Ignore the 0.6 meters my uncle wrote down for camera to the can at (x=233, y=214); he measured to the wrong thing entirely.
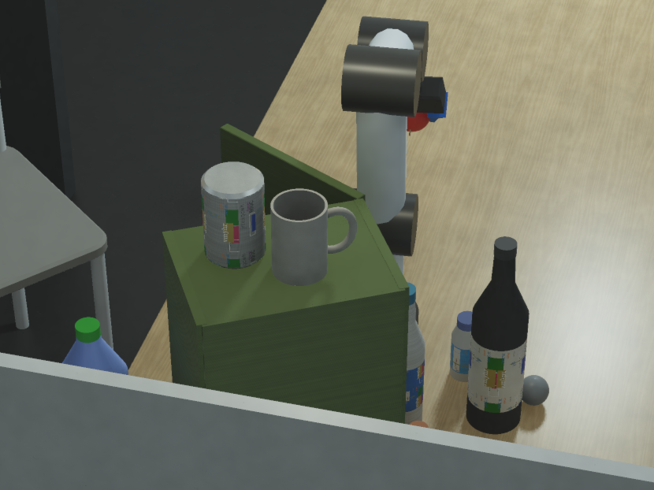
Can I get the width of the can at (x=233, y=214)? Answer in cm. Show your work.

Depth ≈ 219.0 cm
Edge pixels: (202, 215), (264, 214)
Size in the image = √((264 - 202)² + (215 - 214)²) = 62 px
Focal length ≈ 1860 px
Actual size = depth × size in the image / focal length = 219.0 × 62 / 1860 = 7.3 cm
